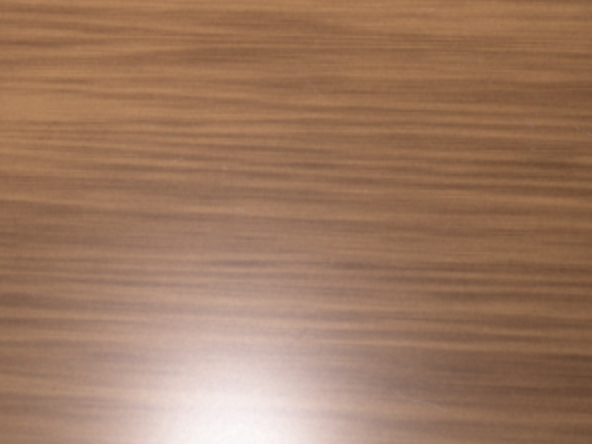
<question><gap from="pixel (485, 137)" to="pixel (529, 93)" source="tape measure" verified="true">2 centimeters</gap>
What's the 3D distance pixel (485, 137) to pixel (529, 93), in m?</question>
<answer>0.02m</answer>
